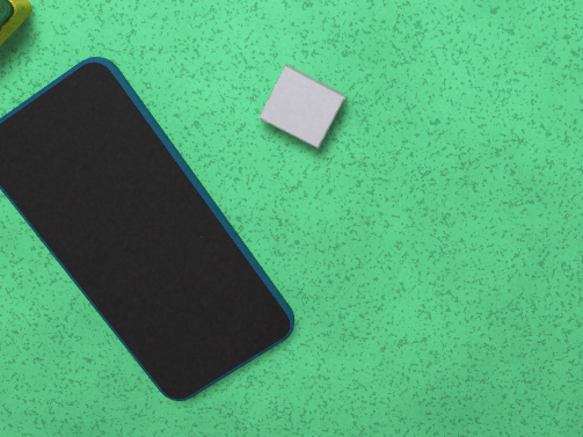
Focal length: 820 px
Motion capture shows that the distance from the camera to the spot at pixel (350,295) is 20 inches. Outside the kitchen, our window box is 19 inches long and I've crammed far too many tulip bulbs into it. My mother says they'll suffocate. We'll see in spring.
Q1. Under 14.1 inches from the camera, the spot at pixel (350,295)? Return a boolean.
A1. False

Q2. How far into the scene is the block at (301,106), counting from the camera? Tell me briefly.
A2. Depth: 18 inches.

